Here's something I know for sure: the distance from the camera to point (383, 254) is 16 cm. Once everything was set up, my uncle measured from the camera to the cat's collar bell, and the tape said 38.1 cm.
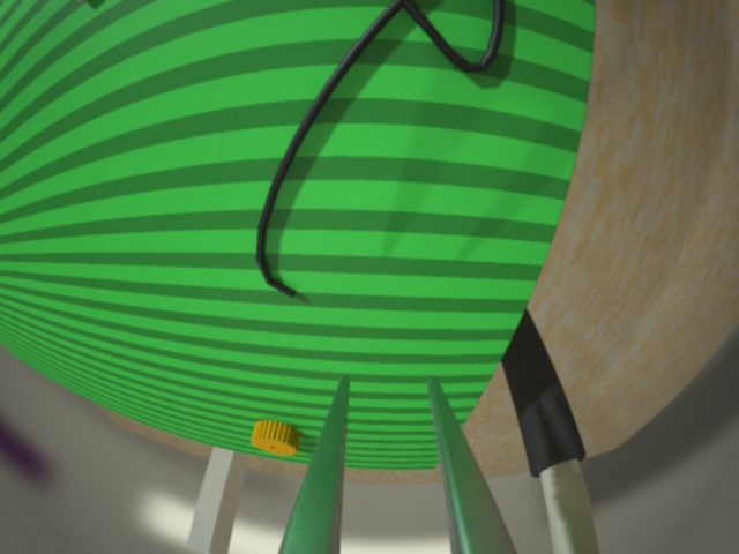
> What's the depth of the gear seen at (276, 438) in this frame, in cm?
27.8
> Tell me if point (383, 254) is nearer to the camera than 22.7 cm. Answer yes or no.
yes
